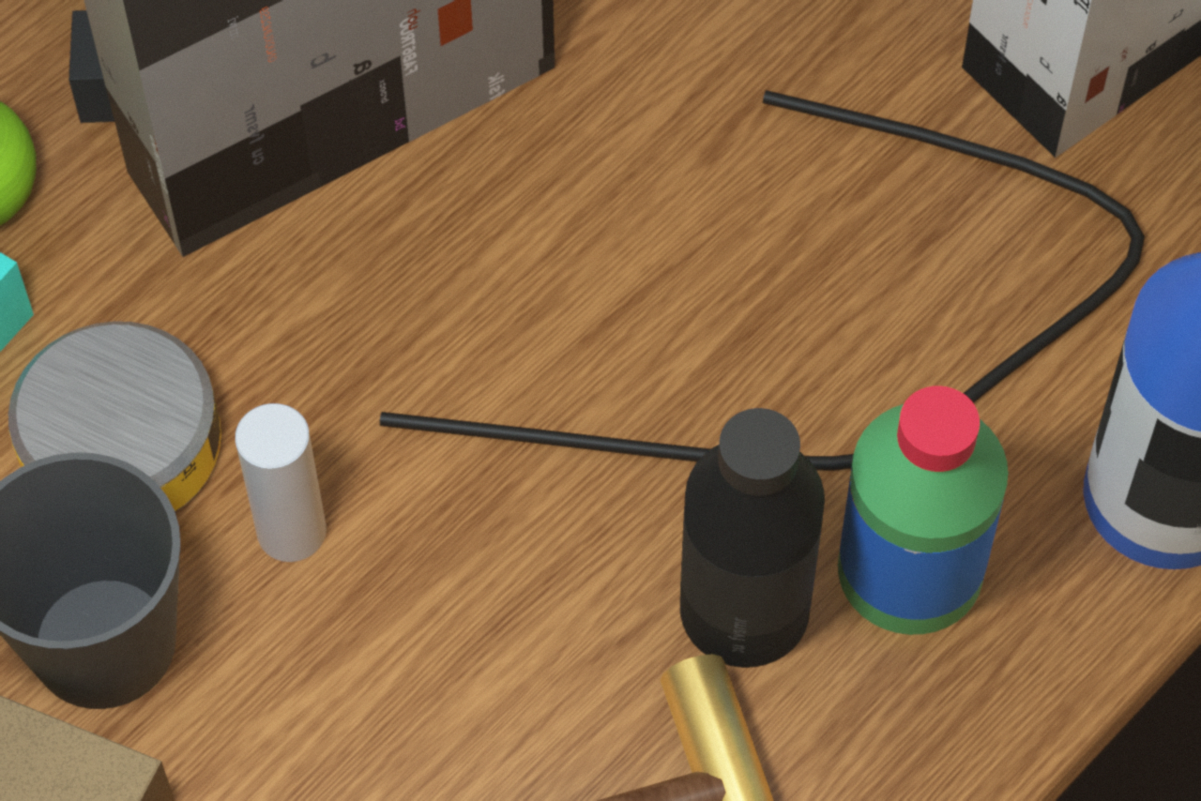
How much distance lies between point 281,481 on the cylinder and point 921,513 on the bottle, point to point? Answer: 9.9 inches
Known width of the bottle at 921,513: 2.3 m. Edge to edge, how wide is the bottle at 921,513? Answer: Roughly 2.3 inches. The 2.3 m figure must have the wrong number or unit.
